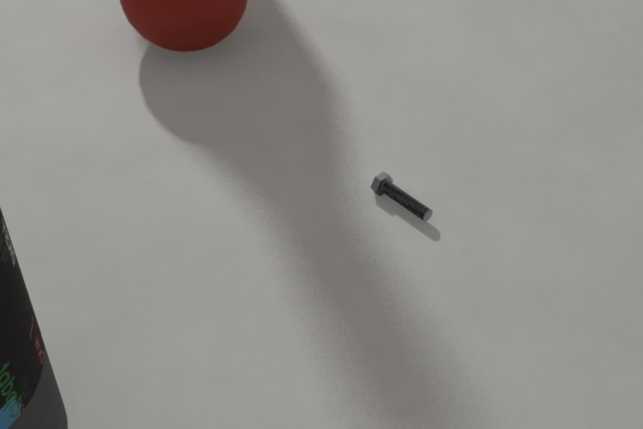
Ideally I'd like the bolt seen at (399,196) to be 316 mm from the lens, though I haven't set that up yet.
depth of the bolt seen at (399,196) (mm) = 400
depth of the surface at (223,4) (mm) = 463
